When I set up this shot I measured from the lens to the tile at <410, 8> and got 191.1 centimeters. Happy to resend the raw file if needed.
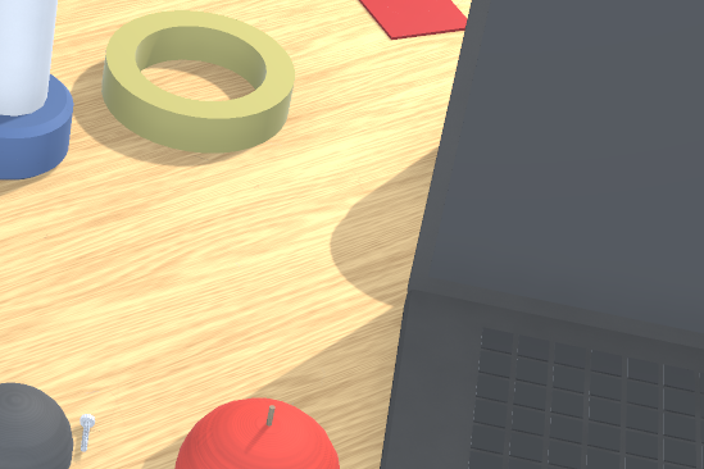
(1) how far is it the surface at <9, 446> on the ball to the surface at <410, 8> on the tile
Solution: 70.8 centimeters
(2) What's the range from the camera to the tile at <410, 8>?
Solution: 191.1 centimeters
